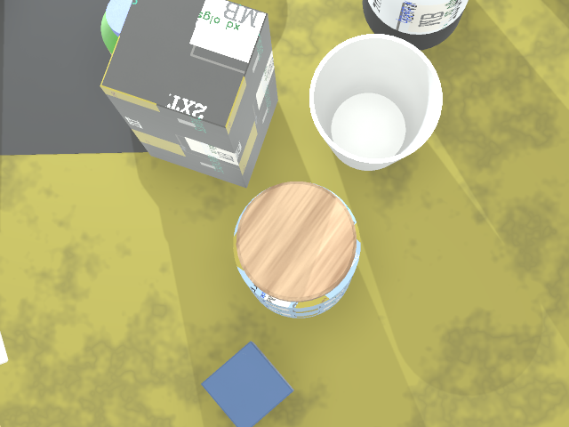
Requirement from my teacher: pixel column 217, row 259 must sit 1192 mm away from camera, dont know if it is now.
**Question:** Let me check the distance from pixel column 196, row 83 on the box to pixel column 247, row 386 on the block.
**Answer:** roughly 231 mm

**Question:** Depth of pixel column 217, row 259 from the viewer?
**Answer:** roughly 801 mm

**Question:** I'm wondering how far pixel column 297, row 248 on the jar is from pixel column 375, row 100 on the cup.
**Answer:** roughly 199 mm

